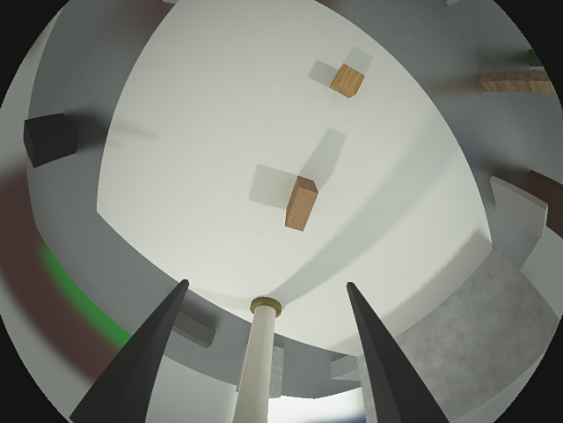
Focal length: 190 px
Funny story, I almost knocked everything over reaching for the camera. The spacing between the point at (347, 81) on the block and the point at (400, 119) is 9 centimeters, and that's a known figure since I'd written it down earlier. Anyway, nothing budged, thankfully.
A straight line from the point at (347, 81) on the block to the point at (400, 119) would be 9 centimeters long.
